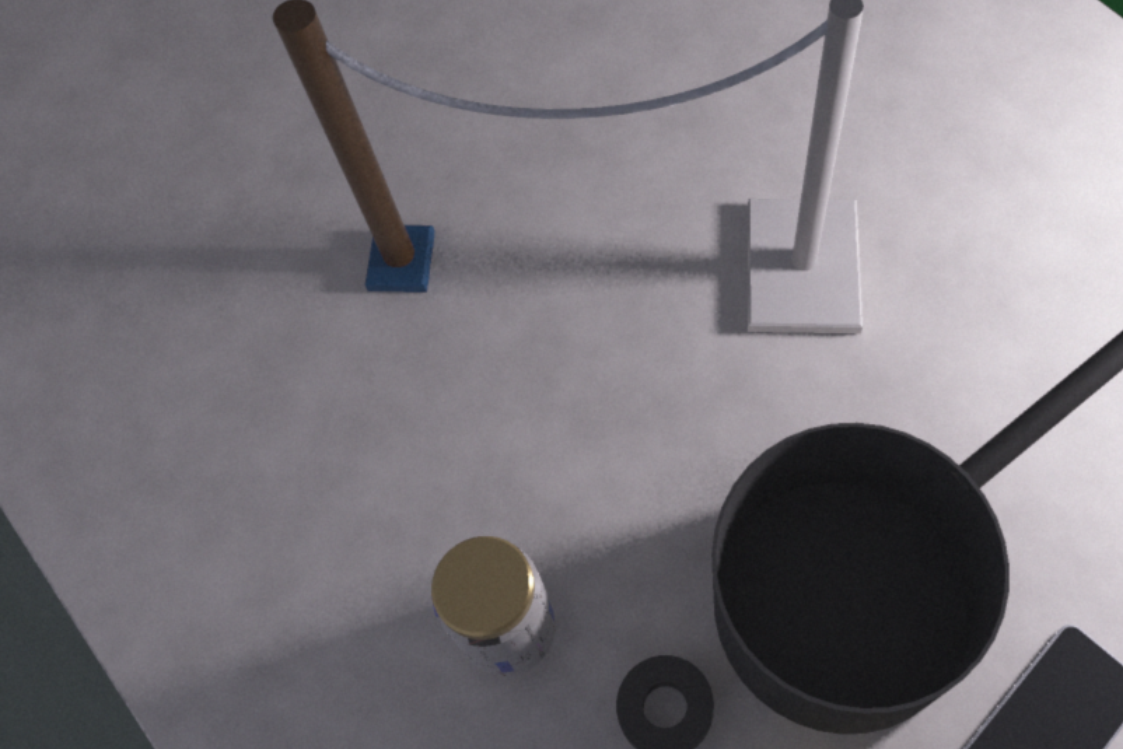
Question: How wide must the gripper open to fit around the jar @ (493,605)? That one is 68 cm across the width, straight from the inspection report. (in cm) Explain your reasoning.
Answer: 68 cm can't be right, so I'll go by the picture.
Depth ≈ 78.4 cm
Edges: (446, 630), (541, 582)
Size in pixels = √((541 − 446)² + (630 − 582)²) = 106 px
Focal length ≈ 1190 px
Real size = depth × size in pixels ÷ focal length = 78.4 × 106 ÷ 1190 = 7.0 cm
